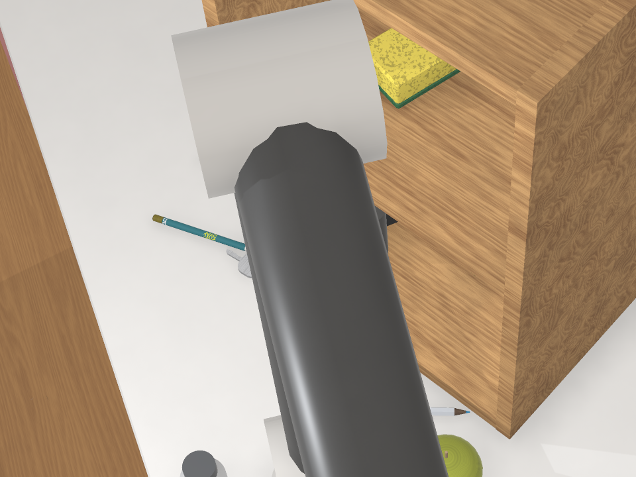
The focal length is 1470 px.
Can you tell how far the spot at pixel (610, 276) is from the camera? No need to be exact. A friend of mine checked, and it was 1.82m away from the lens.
1.82m
